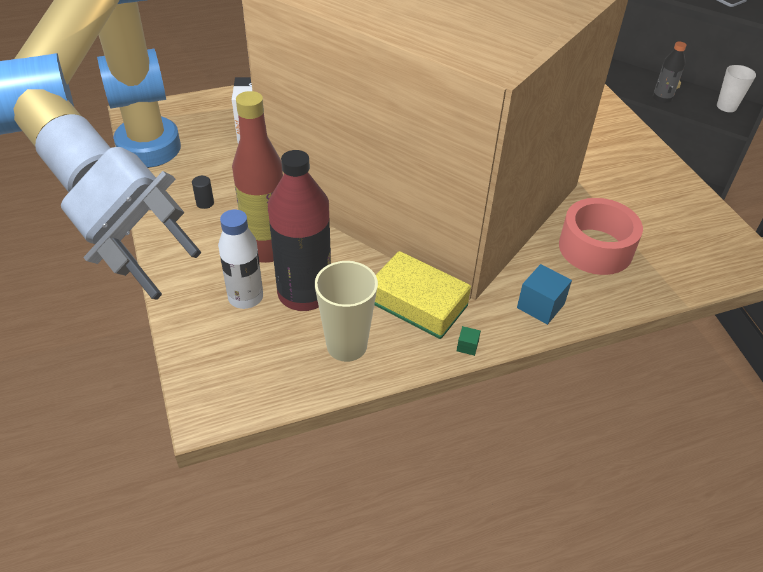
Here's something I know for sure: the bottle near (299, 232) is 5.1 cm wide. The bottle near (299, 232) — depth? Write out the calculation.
Actual size ≈ 5.1 cm, as given
Opposite edges: (271, 233), (329, 227)
Size in pixels = √((329 − 271)² + (233 − 227)²) = 58 px
Focal length ≈ 750 px
Depth = focal length × actual size / size in pixels = 750 × 5.1 / 58 = 65.9 cm
